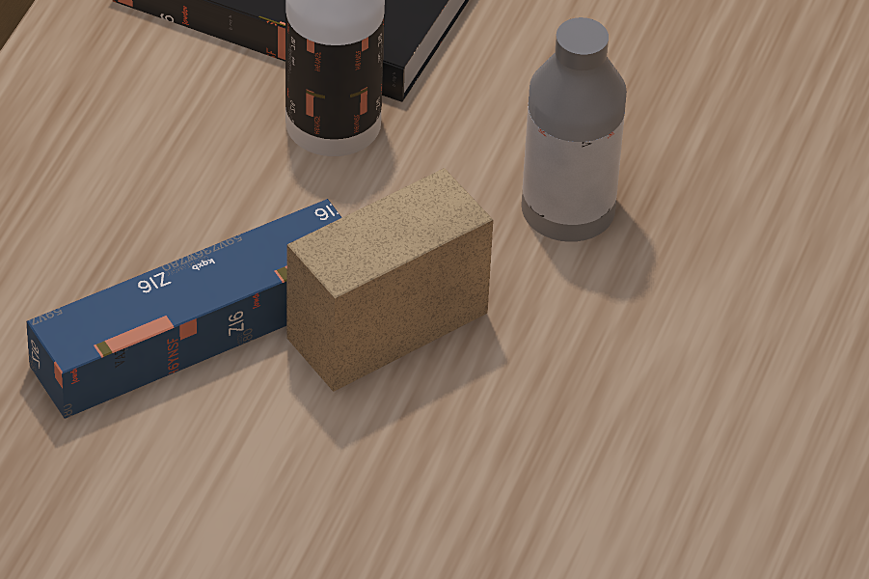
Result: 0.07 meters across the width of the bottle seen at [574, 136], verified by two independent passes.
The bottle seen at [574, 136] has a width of 0.07 meters.
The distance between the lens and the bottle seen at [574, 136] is 2.74 meters.
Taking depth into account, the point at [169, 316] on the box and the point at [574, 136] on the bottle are 0.32 meters apart.
